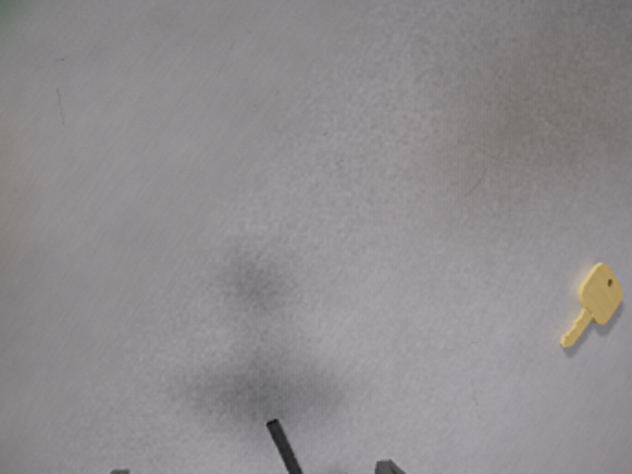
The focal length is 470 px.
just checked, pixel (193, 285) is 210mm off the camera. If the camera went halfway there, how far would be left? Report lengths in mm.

105mm

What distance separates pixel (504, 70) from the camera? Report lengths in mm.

~243mm

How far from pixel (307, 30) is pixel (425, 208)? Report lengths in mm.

~108mm

